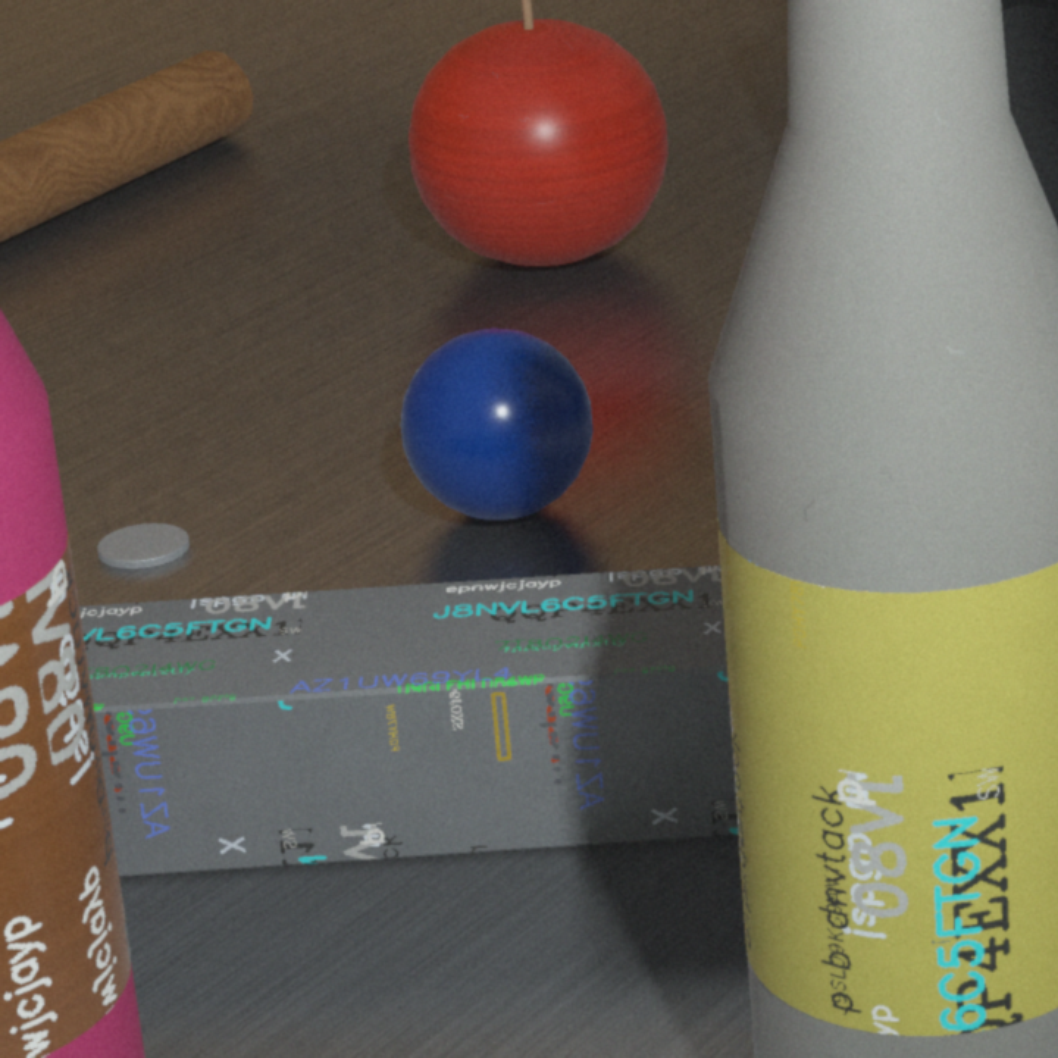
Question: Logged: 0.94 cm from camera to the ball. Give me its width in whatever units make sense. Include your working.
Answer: 0.94 cm can't be right, so I'll go by the picture.
Depth: about 83.5 cm
Edges: (401, 424), (591, 424)
Span in the image = 591 - 401 = 190 px
Focal length: about 3770 px
Actual span = depth * span in the image / focal length = 83.5 * 190 / 3770 = 4.2 cm
